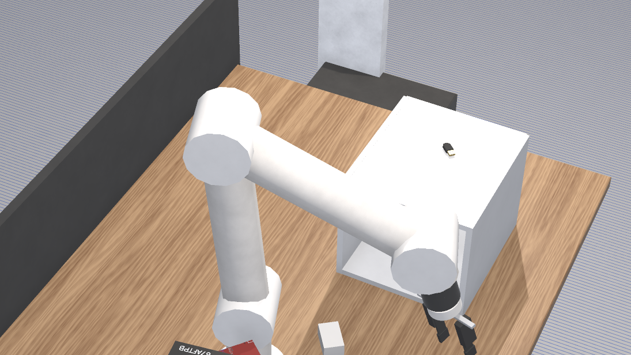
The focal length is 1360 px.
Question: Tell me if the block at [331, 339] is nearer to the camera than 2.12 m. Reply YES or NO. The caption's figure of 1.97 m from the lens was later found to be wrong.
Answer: NO

